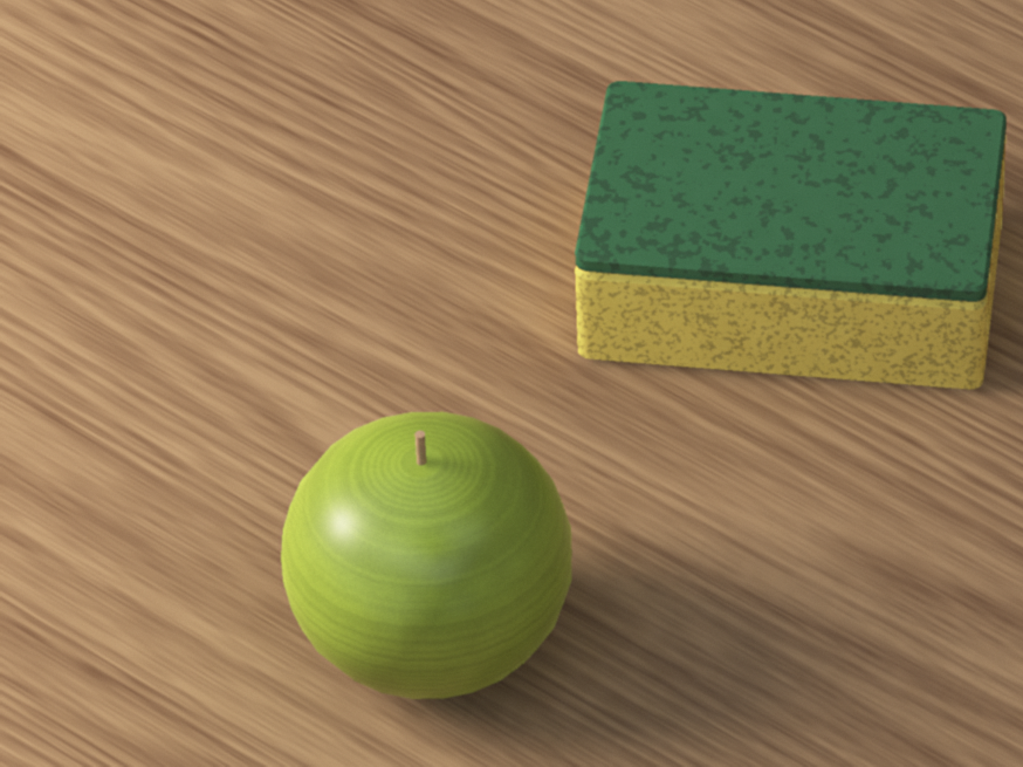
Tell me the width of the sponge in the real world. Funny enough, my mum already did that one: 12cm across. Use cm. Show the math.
Real size = 12.0 cm (as stated)
No estimate is needed, so the answer is 12.0 cm.
